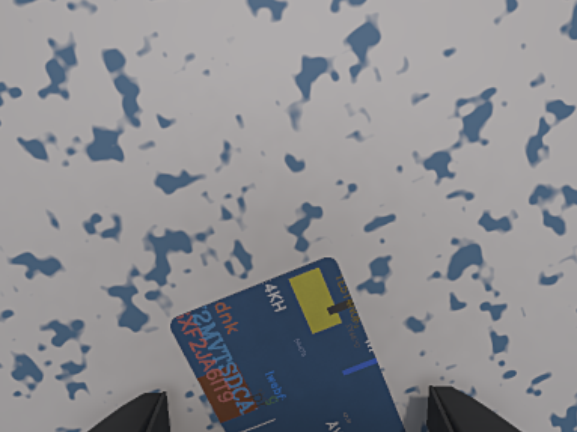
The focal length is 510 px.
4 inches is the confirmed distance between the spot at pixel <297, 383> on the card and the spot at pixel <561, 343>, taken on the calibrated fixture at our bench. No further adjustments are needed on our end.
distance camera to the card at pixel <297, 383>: 7 inches
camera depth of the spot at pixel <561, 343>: 8 inches
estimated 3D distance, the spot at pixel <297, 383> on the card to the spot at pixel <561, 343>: 4 inches
